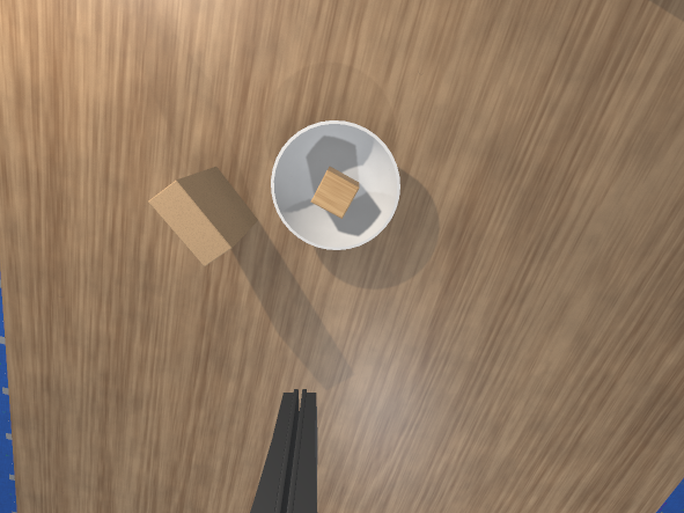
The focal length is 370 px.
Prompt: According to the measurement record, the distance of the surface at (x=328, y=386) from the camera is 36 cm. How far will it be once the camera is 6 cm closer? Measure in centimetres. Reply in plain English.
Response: Going by the figure you gave, it's 30 cm.

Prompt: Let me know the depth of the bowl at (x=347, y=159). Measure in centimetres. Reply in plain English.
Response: The depth is 28.1 cm.

